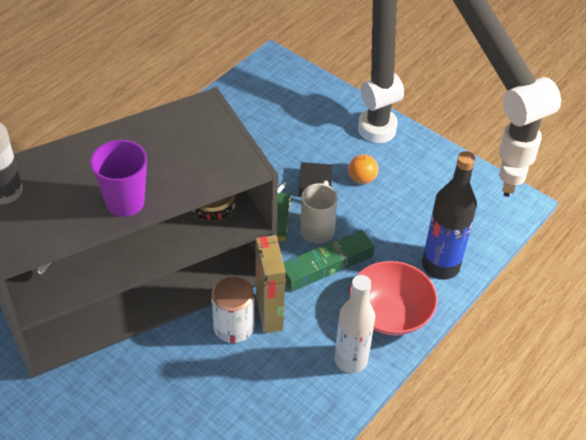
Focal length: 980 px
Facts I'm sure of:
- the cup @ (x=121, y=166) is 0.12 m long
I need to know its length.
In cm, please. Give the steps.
Physical size = 12.0 cm (given)
Answer: 12.0 cm
